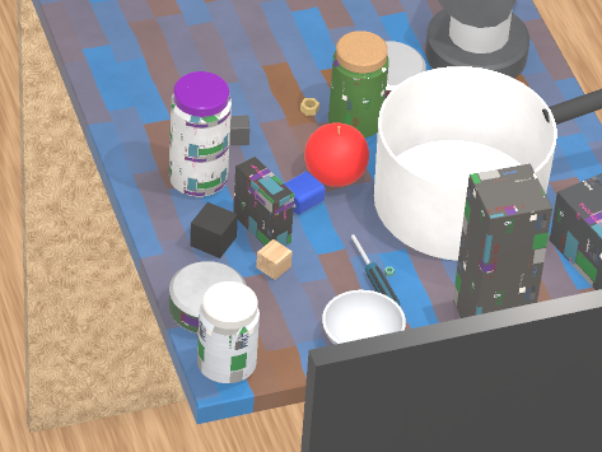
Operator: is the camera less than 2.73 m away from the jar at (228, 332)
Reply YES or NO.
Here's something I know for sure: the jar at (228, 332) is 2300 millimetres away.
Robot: YES
